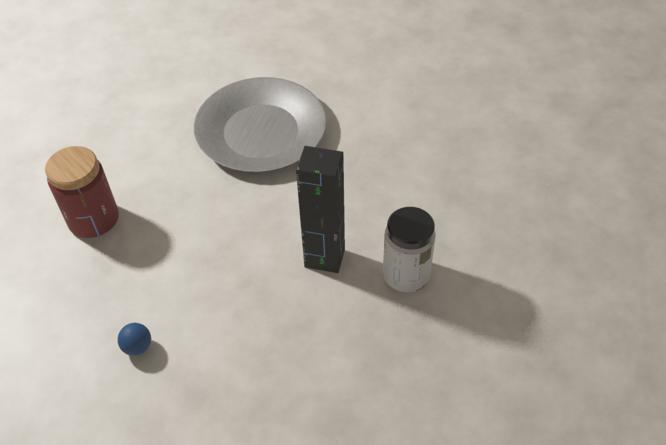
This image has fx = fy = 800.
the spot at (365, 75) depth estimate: 1.251 m
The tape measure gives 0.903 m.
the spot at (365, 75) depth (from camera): 0.903 m
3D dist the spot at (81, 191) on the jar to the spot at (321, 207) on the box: 0.222 m
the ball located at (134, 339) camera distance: 0.67 m
